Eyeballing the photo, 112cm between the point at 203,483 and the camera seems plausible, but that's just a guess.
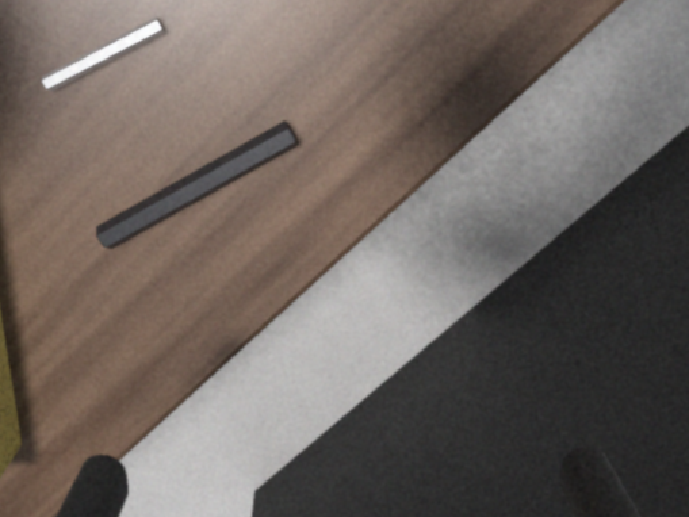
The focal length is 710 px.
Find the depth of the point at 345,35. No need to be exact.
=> Depth: 16cm.
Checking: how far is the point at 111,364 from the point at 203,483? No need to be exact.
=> It's about 83cm.
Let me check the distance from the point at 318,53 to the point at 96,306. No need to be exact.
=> 9cm or so.
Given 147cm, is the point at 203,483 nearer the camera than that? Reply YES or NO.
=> YES.
